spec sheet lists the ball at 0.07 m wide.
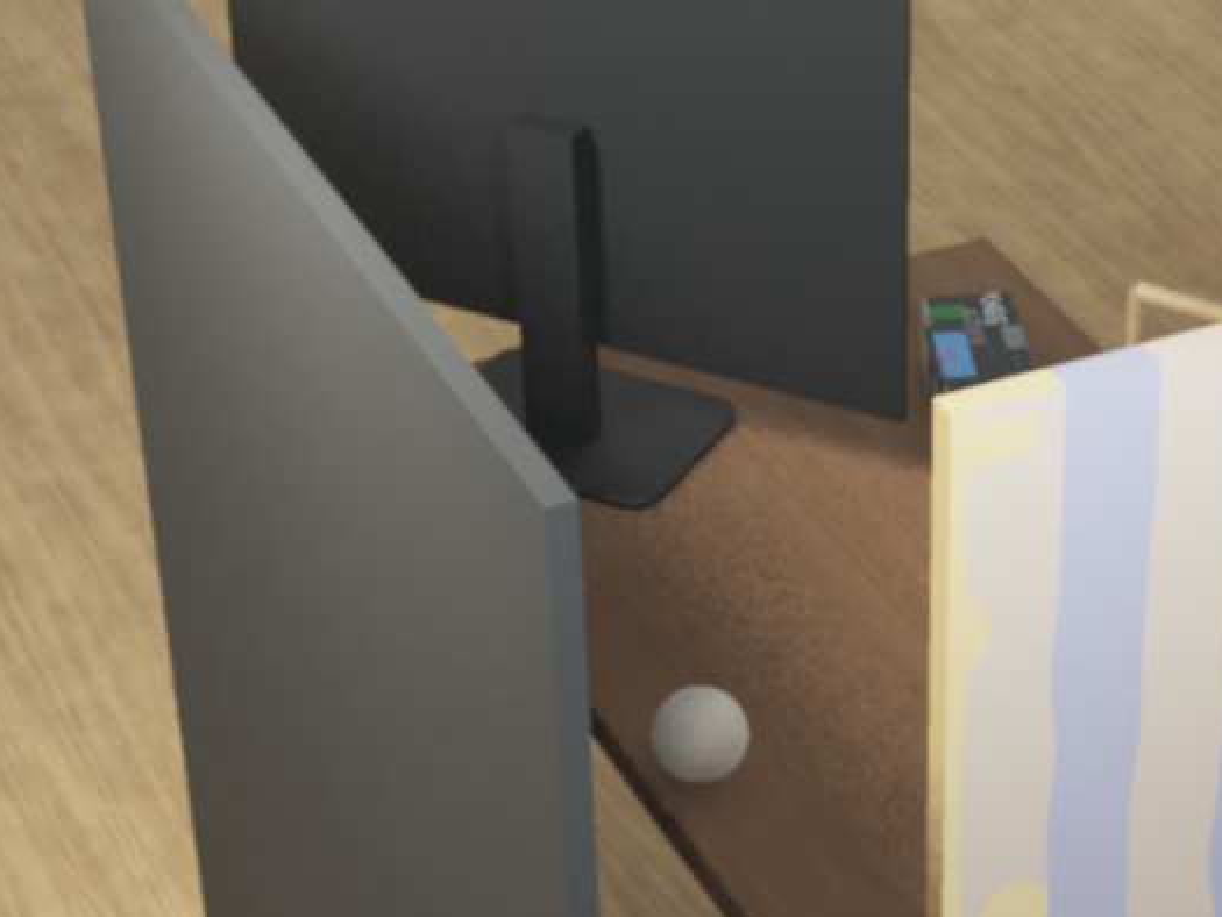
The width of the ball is 0.07 m.
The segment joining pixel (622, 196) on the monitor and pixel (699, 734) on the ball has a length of 0.53 m.
